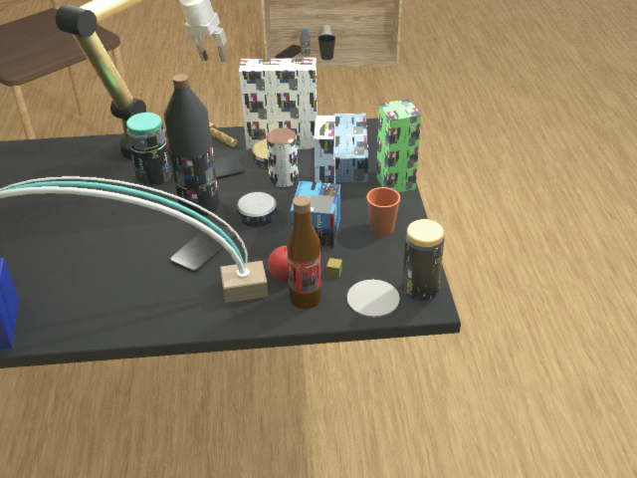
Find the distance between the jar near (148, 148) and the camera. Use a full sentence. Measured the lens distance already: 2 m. Seen from the camera, the jar near (148, 148) lies at a depth of 2 m.
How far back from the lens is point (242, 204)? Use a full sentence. Relative to the camera, point (242, 204) sits at a depth of 1.94 m.
